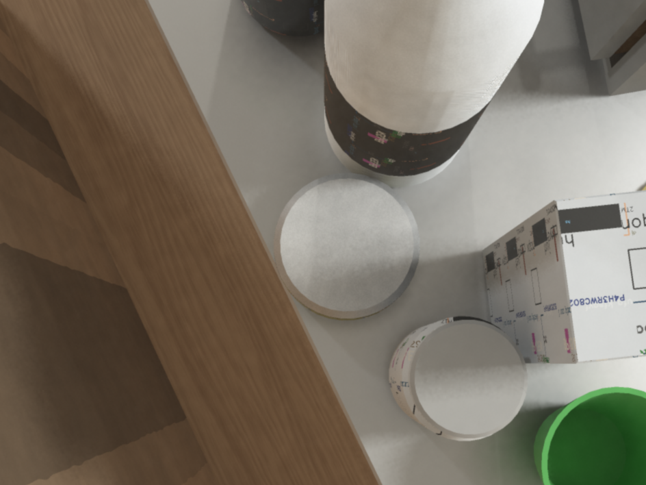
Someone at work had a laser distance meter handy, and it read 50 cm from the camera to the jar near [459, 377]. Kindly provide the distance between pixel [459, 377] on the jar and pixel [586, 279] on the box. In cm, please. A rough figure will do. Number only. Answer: 9
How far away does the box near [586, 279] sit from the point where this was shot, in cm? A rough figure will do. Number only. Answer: 44
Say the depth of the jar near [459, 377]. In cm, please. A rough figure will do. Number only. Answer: 50
